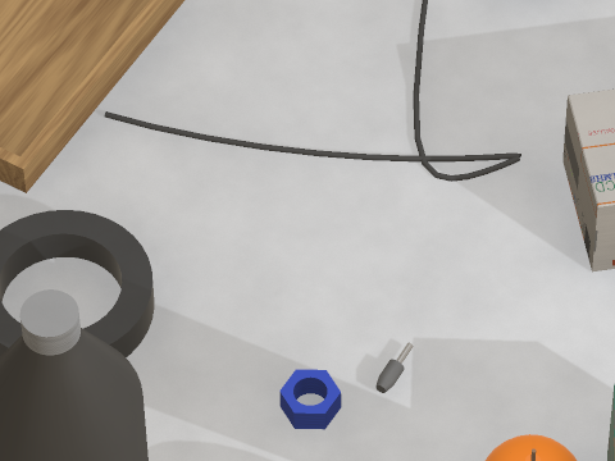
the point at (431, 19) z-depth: 8 feet.
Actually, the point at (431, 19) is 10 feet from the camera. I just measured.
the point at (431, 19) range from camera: 10 feet.
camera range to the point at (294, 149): 10 feet.
